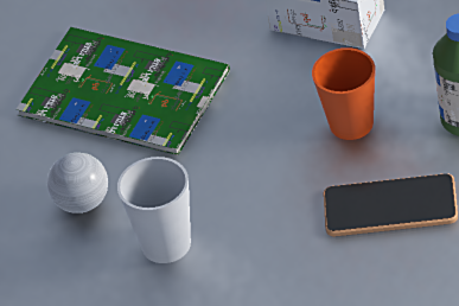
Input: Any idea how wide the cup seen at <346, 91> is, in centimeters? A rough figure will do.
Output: Around 6 centimeters across.
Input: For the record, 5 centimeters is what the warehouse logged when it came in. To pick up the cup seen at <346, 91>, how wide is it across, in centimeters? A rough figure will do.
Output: That's given as 5 centimeters.
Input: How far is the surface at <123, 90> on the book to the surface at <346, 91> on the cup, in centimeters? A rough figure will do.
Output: It comes to 24 centimeters.
